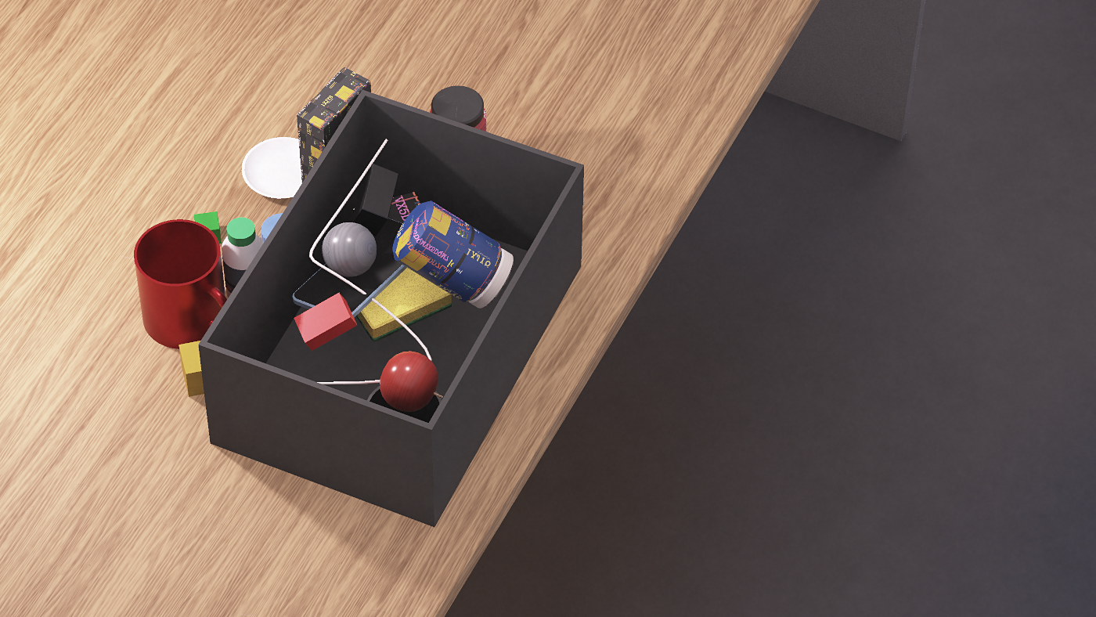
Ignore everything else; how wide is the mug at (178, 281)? Around 0.09m
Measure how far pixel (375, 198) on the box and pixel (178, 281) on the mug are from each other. Around 0.26m
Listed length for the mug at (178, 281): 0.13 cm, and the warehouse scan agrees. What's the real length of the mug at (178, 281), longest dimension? It looks closer to 0.13m, so I'd double-check that 0.13 cm.
